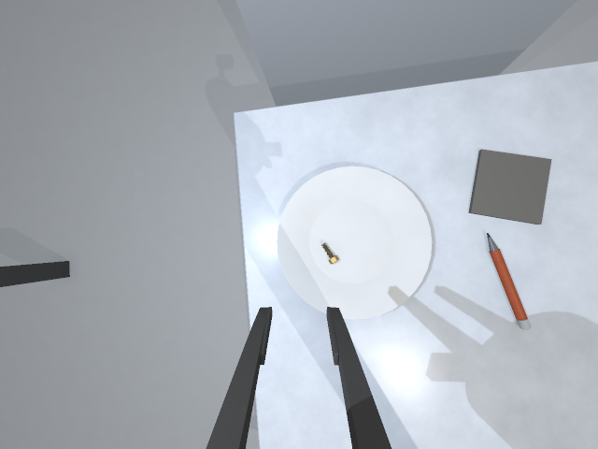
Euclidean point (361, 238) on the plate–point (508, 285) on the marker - 0.201 m
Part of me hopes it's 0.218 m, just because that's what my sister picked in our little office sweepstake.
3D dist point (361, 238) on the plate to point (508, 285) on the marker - 0.201 m
